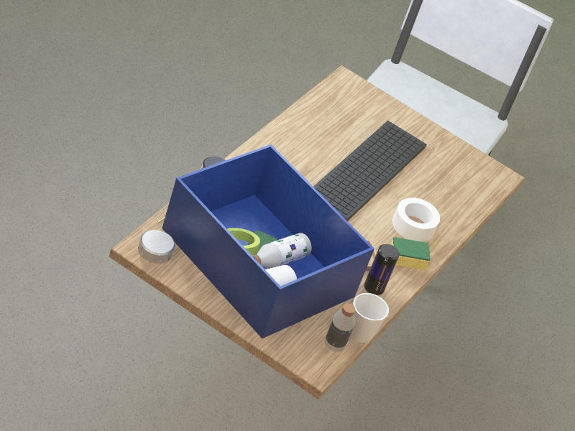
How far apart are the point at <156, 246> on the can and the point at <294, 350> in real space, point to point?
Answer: 0.41 meters.
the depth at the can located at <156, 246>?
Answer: 3.91 meters.
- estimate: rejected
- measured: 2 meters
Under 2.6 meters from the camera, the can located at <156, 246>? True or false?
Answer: True.
